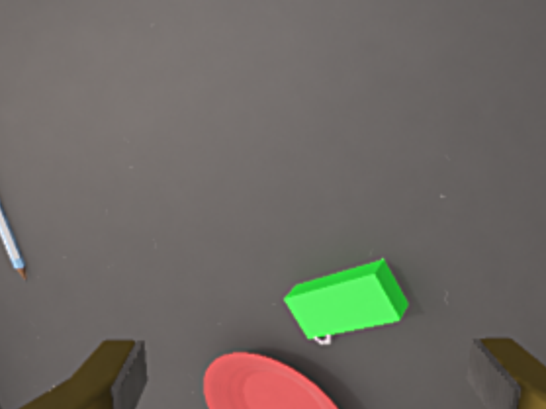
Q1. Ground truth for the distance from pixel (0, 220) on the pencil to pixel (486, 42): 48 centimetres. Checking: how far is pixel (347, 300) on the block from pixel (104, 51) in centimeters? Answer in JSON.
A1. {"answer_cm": 24.1}

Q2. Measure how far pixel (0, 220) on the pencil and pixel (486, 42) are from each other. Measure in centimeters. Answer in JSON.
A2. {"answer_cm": 48}

